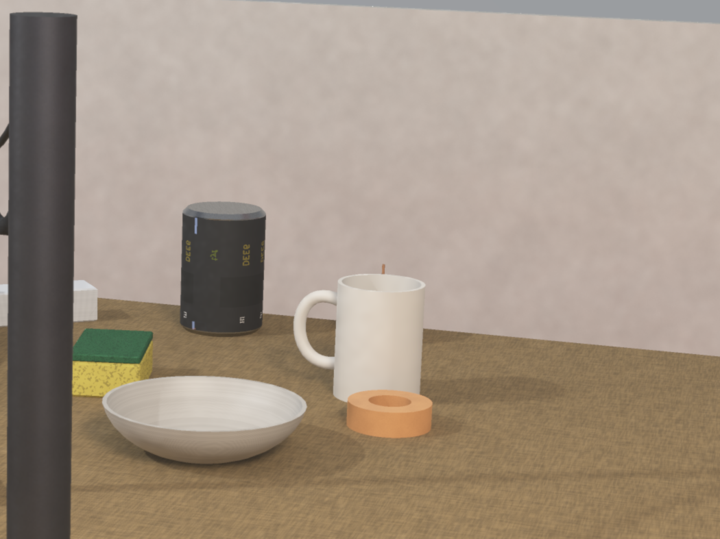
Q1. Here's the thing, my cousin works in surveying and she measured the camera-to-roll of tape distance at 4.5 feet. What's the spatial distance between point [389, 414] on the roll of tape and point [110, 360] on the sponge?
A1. ~0.7 feet

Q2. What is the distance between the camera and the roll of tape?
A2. 4.5 feet

